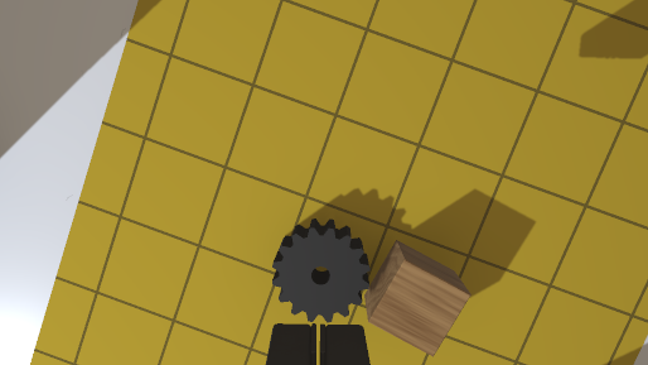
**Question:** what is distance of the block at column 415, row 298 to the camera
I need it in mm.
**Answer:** around 246 mm

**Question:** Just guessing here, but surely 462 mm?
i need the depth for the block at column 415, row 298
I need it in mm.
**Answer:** around 246 mm

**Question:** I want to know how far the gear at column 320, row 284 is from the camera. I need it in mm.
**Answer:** around 261 mm

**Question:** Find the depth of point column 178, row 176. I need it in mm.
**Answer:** around 276 mm

